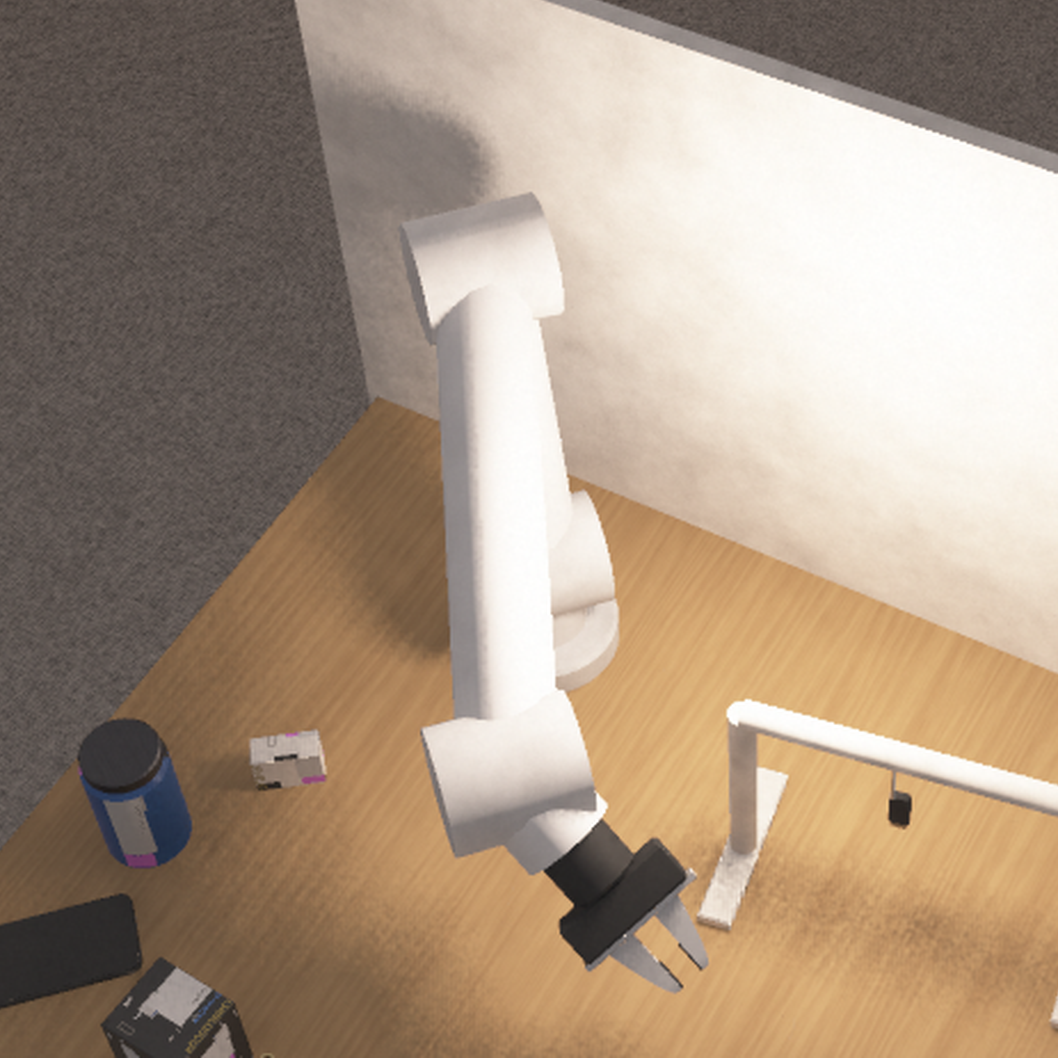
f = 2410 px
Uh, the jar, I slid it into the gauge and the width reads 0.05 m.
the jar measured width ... 0.05 m
